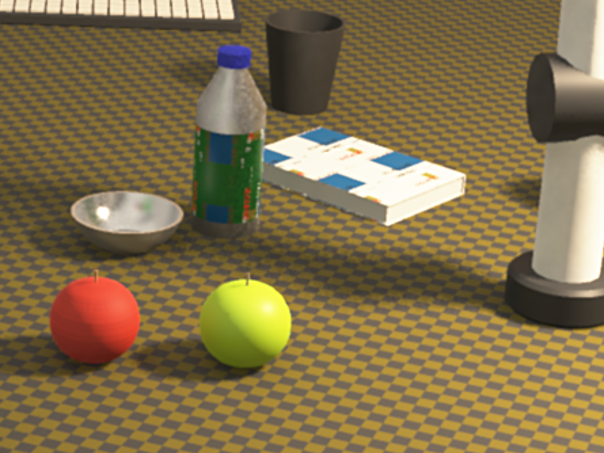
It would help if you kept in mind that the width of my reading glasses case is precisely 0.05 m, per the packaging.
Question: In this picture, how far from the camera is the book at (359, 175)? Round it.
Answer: 2 m

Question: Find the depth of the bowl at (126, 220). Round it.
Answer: 1.9 m

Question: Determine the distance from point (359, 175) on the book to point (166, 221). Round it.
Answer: 0.2 m

